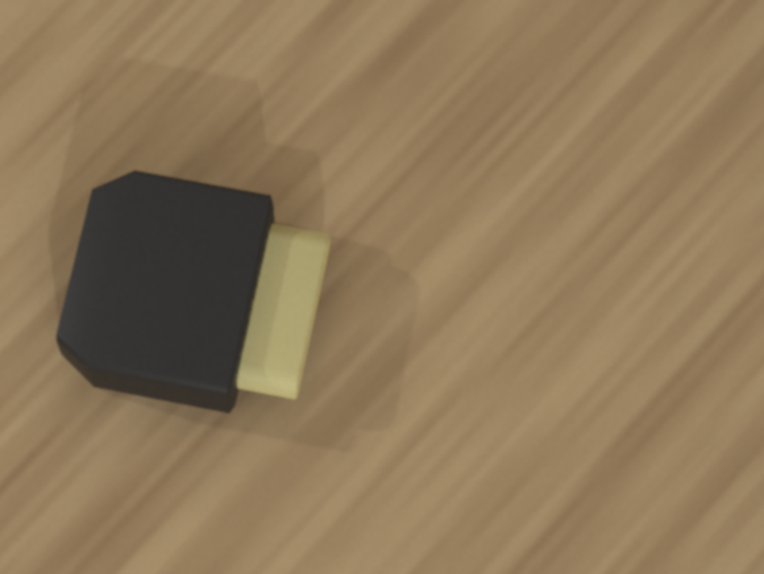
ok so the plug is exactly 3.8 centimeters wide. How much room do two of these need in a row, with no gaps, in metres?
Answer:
0.076
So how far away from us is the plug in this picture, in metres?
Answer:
0.377
